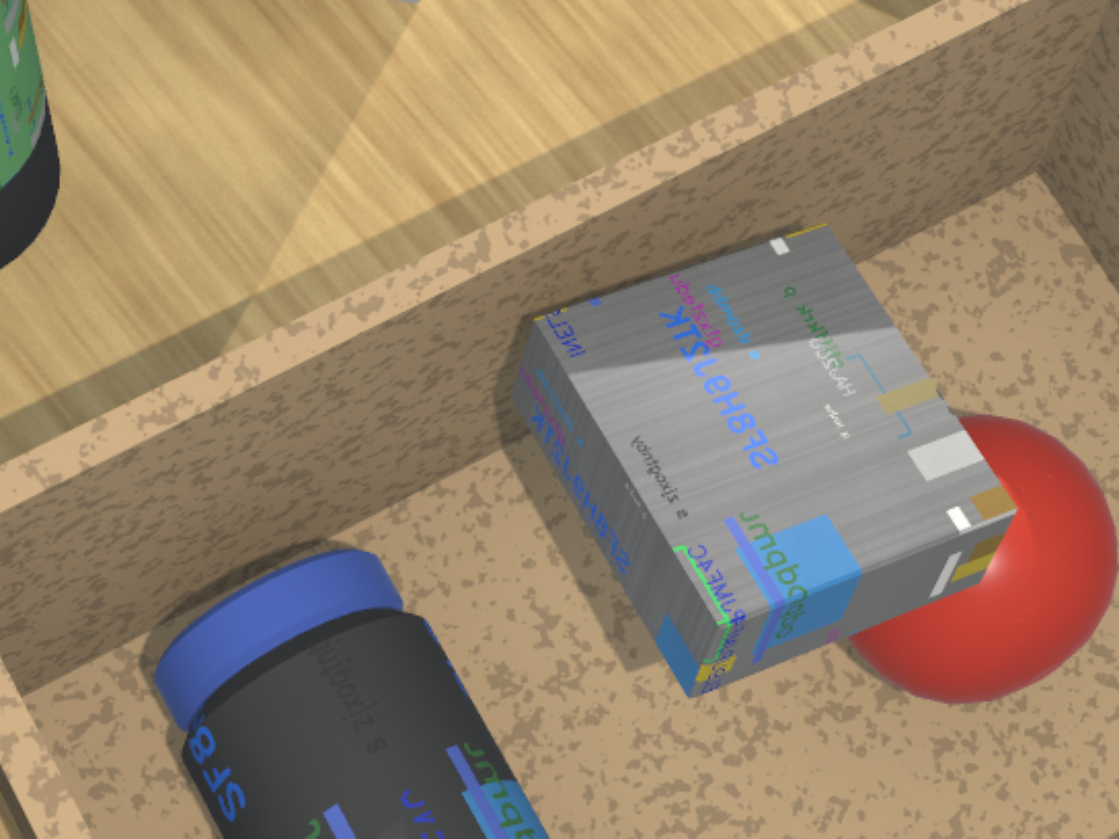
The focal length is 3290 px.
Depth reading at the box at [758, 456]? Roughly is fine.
27 inches.

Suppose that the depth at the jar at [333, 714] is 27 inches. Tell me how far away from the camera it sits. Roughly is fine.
27 inches.

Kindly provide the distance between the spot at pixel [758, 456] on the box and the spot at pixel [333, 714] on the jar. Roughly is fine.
4 inches.

